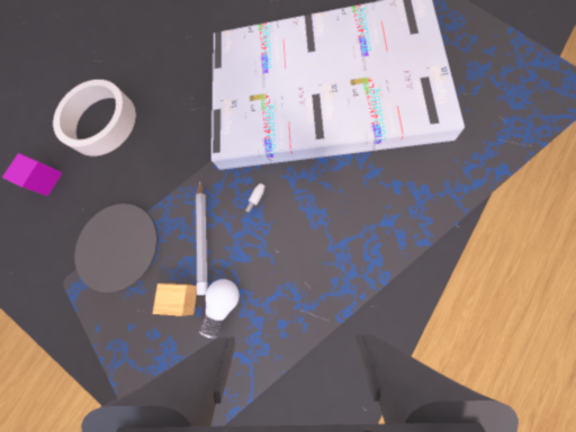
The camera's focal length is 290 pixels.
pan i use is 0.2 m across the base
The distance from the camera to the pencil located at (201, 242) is 0.3 m.
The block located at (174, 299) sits 0.27 m from the camera.
